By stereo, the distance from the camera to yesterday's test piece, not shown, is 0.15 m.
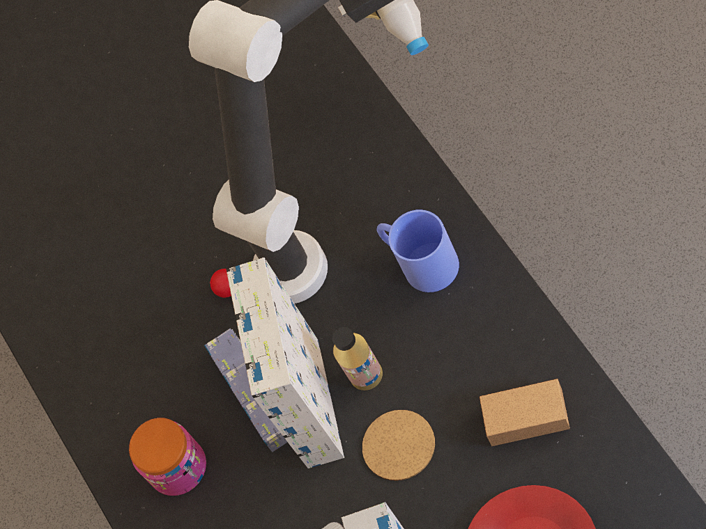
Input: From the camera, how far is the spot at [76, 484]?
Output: 3.79 m
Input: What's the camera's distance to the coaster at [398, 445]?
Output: 2.75 m
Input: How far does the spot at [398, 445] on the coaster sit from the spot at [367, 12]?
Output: 0.61 m
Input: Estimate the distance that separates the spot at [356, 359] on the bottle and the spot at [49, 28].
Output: 0.89 m
